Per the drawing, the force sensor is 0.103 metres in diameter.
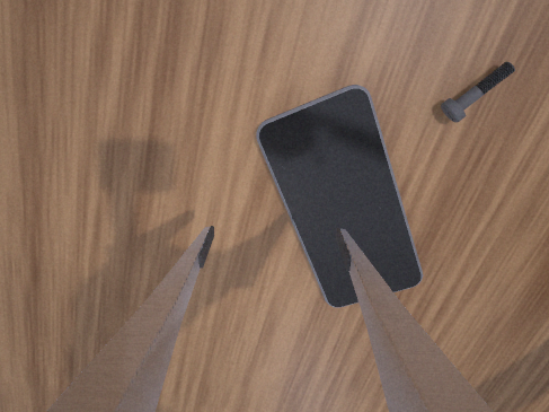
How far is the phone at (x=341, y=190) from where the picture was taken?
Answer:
0.222 metres
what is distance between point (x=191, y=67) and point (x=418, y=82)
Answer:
0.144 metres
